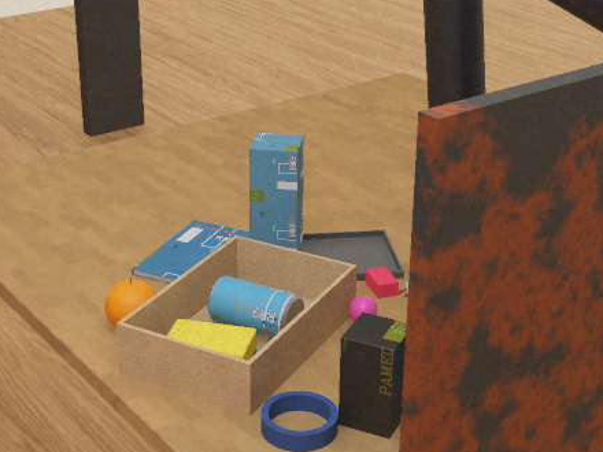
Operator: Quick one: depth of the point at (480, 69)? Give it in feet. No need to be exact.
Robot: 5 feet
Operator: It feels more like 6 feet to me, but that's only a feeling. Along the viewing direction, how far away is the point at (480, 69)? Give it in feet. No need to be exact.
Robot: 5 feet
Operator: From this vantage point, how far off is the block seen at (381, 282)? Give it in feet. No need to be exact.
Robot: 6 feet
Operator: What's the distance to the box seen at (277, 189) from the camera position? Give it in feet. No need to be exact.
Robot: 6 feet
